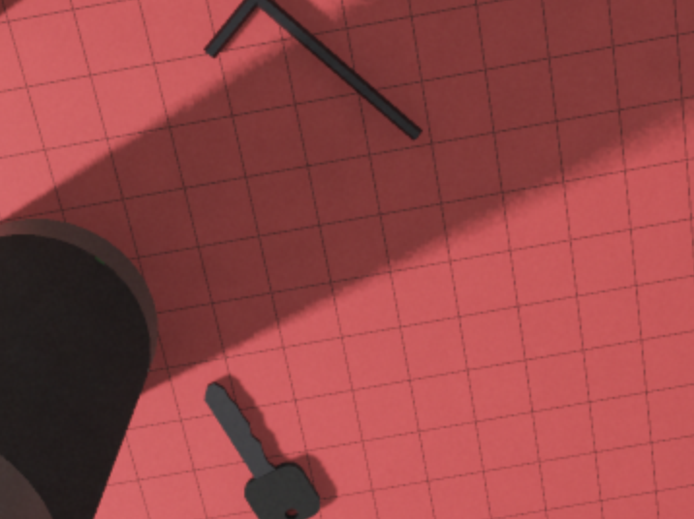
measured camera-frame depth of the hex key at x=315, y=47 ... 29 centimetres
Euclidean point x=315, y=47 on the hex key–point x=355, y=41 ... 1 centimetre
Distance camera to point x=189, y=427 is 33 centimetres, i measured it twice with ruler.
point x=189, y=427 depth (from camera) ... 33 centimetres
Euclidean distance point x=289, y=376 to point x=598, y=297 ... 9 centimetres
